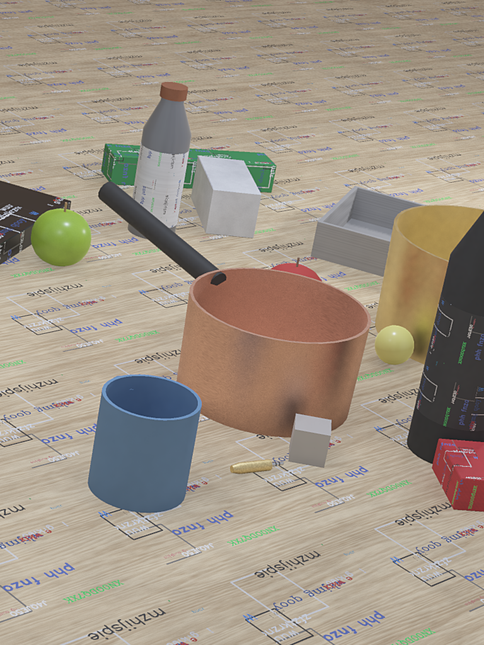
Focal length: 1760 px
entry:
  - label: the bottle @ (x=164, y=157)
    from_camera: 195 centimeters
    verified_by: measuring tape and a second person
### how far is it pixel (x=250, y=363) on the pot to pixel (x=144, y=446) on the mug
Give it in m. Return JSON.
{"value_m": 0.19}

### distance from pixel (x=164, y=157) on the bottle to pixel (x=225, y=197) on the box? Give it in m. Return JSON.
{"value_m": 0.11}

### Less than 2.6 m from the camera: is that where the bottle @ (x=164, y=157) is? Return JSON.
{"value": true}

